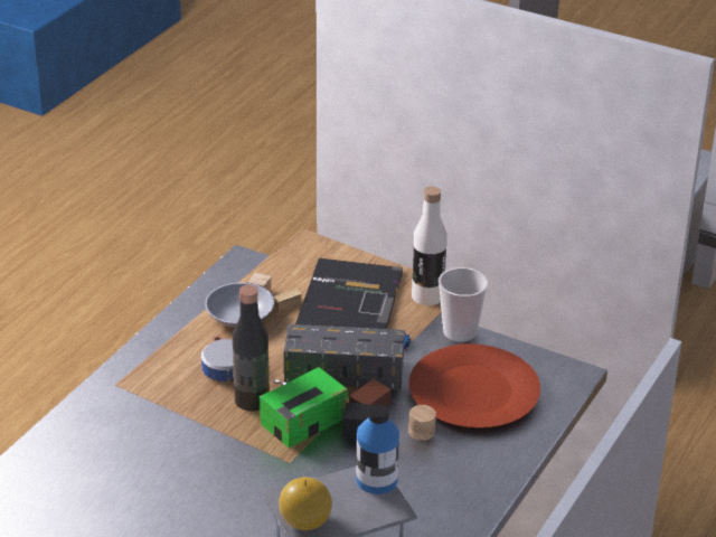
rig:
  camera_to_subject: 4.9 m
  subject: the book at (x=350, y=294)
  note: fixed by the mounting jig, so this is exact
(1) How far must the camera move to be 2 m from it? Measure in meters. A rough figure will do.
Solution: 2.9 m
